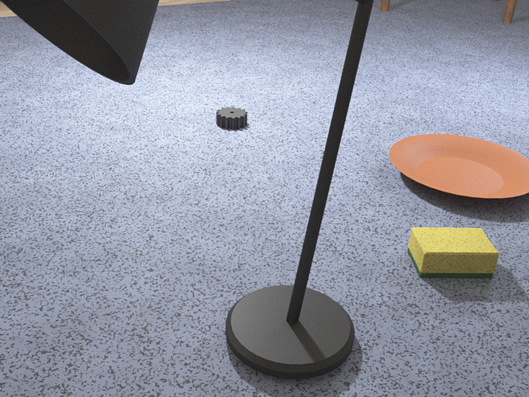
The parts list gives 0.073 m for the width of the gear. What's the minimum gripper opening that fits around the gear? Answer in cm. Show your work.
Real size ≈ 7.3 cm, as given
No estimate is needed, so the answer is 7.3 cm.
